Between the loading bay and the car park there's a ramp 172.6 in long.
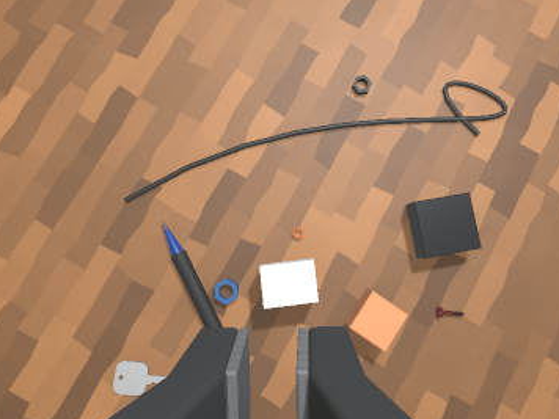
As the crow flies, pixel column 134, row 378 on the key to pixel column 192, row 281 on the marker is 3.8 in.
